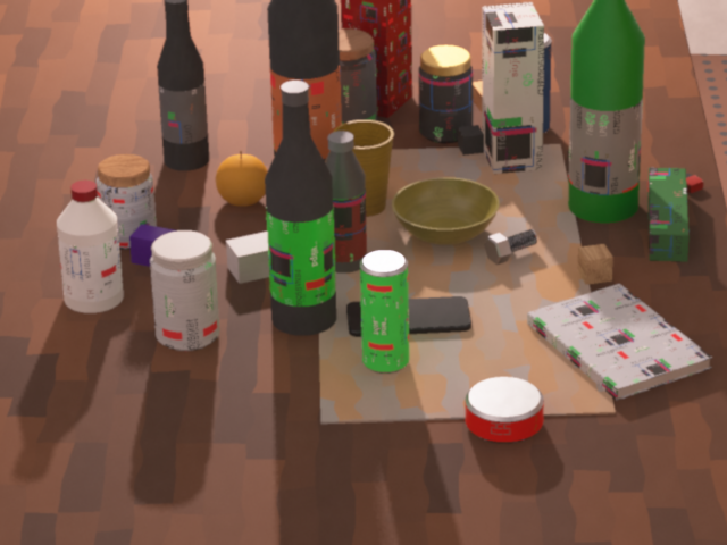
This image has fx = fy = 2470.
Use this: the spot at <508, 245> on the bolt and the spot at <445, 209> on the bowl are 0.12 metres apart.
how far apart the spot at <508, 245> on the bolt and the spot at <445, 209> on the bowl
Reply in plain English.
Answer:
In the real scene, the spot at <508, 245> on the bolt and the spot at <445, 209> on the bowl are separated by 0.12 metres, point to point.
